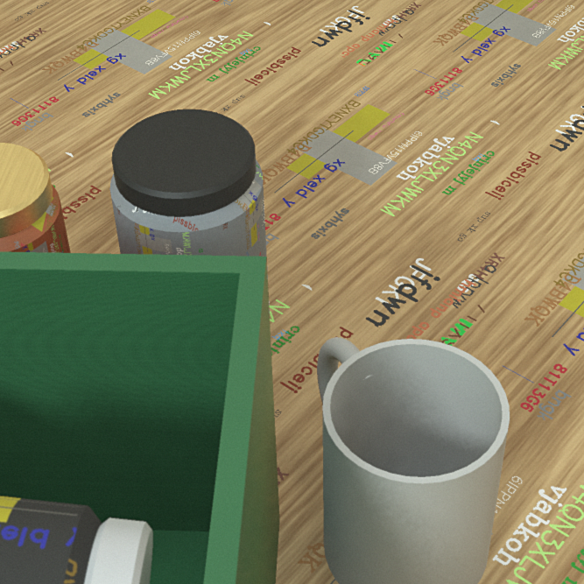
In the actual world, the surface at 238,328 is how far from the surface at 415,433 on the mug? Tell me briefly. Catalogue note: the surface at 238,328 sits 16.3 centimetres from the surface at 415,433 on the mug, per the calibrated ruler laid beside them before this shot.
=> 16.3 centimetres
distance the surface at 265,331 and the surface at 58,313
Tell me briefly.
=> 8.1 centimetres
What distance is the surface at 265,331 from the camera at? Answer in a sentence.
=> The camera is 45.7 centimetres from the surface at 265,331.
